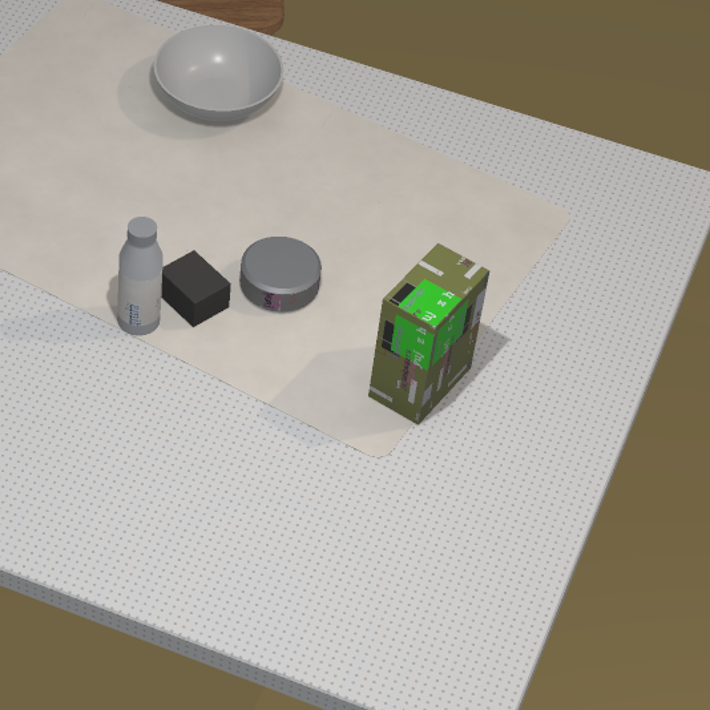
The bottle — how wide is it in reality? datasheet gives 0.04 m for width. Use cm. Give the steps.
Actual span = 4.0 cm (from the question)
So the width is 4.0 cm.
